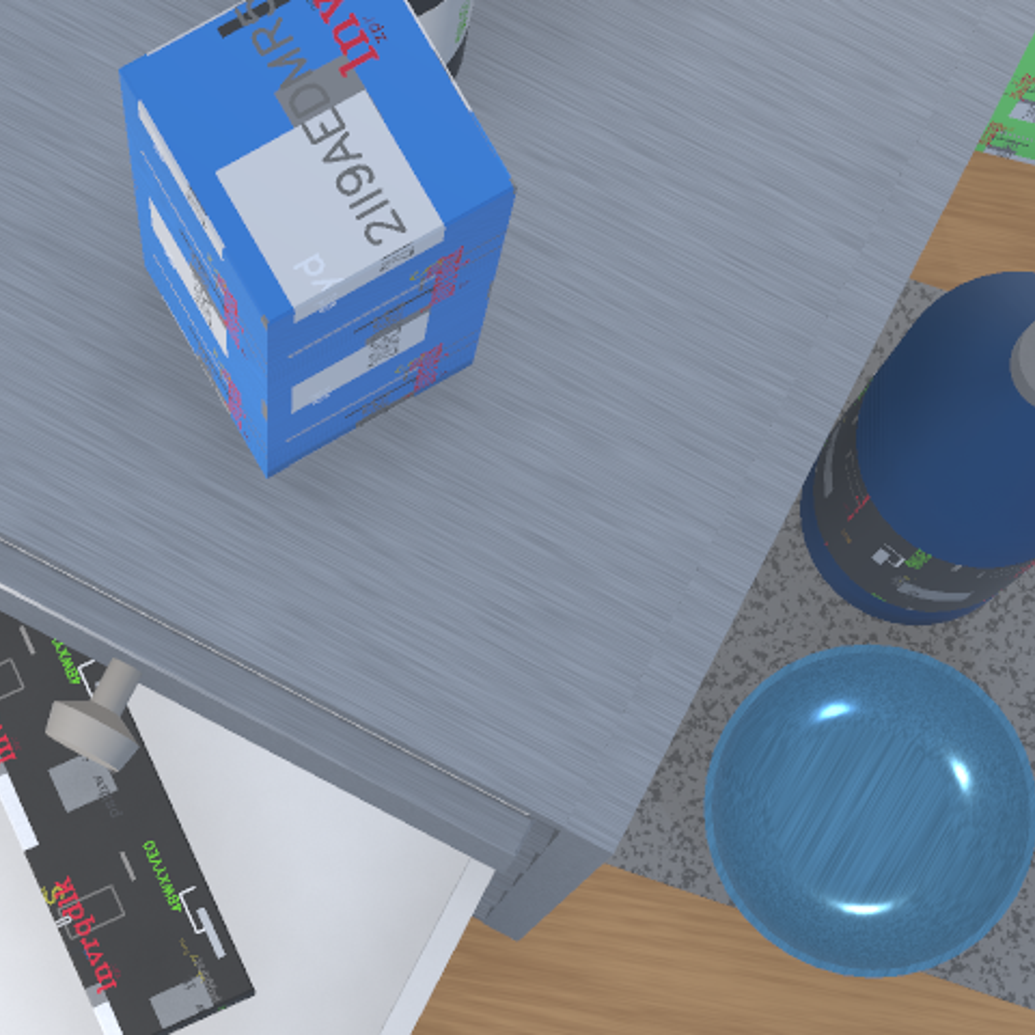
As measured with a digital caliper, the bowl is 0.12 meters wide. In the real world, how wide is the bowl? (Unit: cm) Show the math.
Physical size = 12.0 cm (your figure)
No estimate is needed, so the answer is 12.0 cm.
